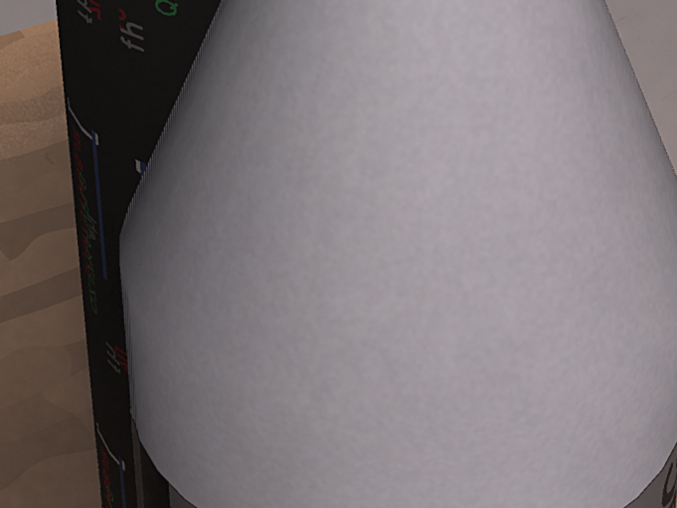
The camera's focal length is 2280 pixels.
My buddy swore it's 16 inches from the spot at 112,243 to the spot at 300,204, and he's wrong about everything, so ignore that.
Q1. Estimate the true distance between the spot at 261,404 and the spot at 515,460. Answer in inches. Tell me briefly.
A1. I'd say 0.9 inches.

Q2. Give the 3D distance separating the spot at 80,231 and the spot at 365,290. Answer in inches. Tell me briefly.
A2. I'd say 5.3 inches.

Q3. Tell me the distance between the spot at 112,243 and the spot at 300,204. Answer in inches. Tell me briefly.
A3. The distance is about 4.7 inches.

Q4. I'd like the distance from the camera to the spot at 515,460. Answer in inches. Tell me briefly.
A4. Estimated at 7.8 inches.

